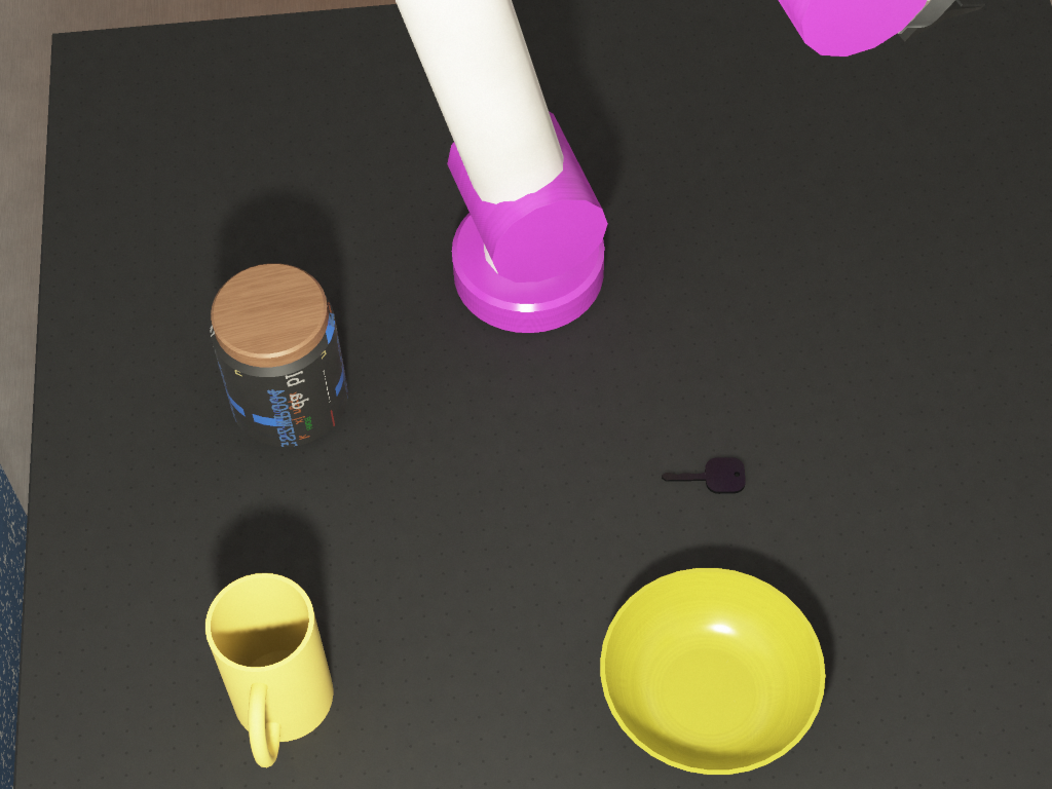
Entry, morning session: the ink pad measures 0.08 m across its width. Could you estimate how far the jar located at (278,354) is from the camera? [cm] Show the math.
True span ≈ 8.2 cm
Edge pixels: (221, 371), (338, 338)
Span in the image = √((338 − 221)² + (371 − 338)²) = 122 px
Focal length ≈ 1840 px
Distance = focal length × true span ÷ span in the image = 1840 × 8.2 ÷ 122 = 123.7 cm
